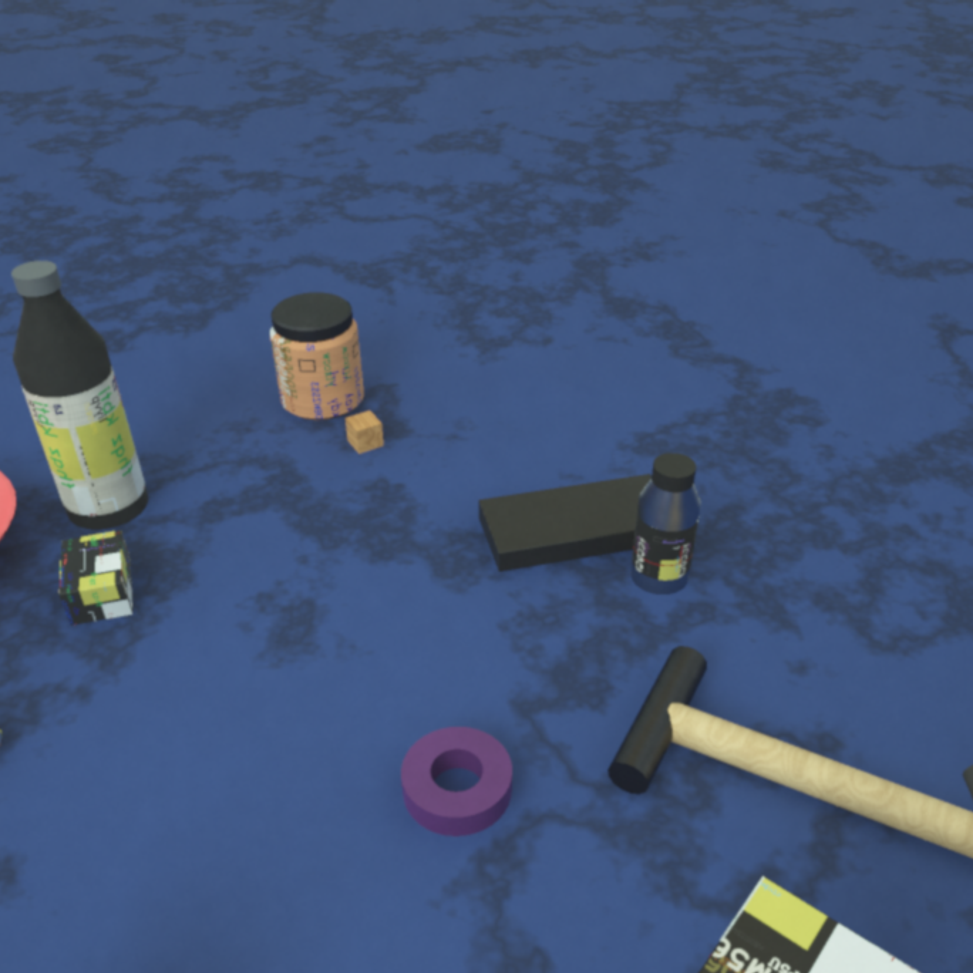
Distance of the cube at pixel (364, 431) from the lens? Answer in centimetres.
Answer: 89 cm
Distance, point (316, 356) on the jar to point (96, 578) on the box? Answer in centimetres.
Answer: 28.5 cm
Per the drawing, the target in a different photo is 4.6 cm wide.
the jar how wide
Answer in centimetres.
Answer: 7.5 cm
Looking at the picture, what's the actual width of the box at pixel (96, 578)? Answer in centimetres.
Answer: 4.9 cm
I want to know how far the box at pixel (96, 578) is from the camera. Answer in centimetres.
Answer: 72.8 cm
